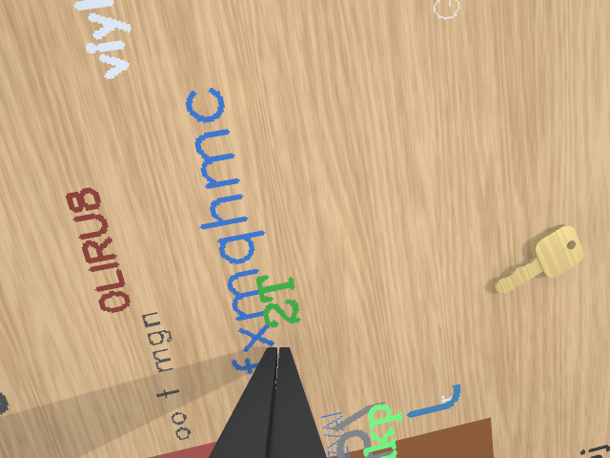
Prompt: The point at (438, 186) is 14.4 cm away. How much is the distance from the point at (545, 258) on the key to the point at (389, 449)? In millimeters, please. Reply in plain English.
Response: A straight line from the point at (545, 258) on the key to the point at (389, 449) would be 113 millimeters long.

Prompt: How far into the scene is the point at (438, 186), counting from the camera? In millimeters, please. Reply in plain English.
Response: Along the camera's viewing axis, the point at (438, 186) is 144 millimeters out.

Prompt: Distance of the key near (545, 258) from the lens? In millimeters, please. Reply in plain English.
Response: The key near (545, 258) has a depth from the camera of 152 millimeters.

